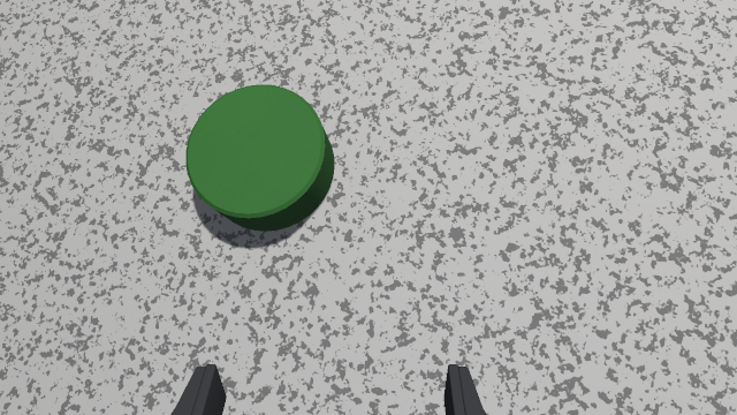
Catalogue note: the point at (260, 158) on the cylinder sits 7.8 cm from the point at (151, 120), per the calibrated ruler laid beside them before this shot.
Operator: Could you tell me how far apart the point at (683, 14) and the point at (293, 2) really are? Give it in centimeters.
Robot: The vector from the point at (683, 14) to the point at (293, 2) has a length of 18.7 cm.
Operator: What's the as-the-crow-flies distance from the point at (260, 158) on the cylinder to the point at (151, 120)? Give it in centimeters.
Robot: As the crow flies, the point at (260, 158) on the cylinder to the point at (151, 120) is 7.8 cm.
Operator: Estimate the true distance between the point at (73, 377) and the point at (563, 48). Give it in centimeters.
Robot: Going straight from the point at (73, 377) to the point at (563, 48) covers 26.5 cm.
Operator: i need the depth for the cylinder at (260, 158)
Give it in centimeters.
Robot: The distance from the camera to the cylinder at (260, 158) is 21.6 cm.
